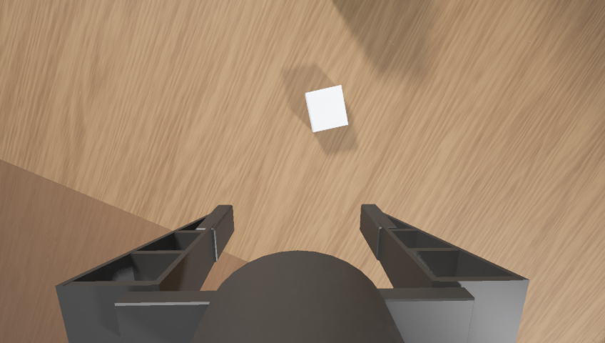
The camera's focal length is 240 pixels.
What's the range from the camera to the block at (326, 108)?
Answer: 0.283 meters.
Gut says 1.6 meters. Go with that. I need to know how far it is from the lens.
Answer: 0.283 meters.
